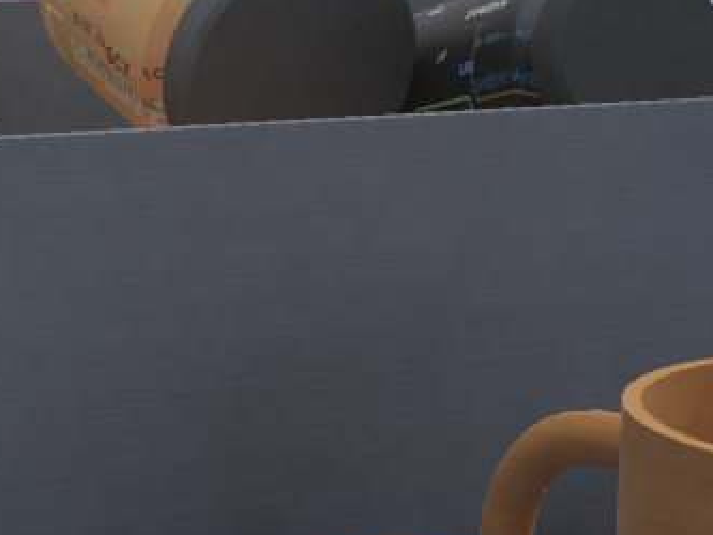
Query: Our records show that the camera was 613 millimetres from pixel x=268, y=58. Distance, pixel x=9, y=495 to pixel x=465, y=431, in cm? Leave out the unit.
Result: 9.9
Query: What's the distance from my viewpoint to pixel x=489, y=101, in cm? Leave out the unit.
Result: 60.8
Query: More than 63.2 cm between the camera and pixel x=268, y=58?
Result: no
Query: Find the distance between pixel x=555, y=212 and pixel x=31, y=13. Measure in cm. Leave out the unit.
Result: 36.8
